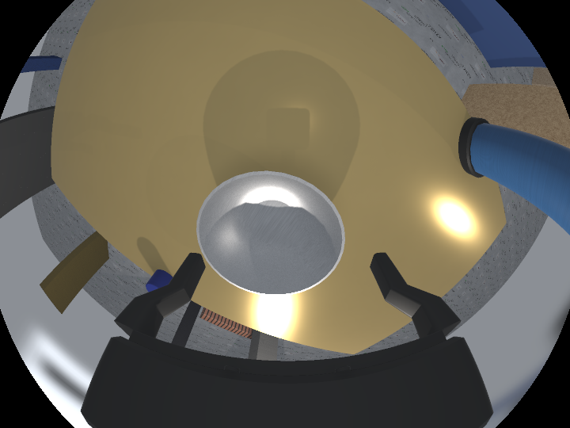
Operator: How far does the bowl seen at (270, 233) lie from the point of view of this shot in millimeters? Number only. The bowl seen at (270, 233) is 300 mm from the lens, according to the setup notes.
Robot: 300
